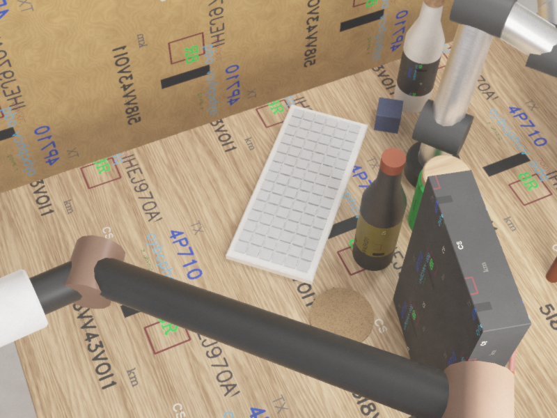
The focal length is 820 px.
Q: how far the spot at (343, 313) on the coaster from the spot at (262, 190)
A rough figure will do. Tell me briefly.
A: About 23cm apart.
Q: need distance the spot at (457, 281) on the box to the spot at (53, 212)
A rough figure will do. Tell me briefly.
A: 65cm
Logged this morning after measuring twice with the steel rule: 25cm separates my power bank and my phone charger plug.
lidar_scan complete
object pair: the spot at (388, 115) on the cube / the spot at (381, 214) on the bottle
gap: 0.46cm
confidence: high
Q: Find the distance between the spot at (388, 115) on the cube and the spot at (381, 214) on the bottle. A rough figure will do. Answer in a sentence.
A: Roughly 28cm. The 0.46cm figure must have the wrong number or unit.
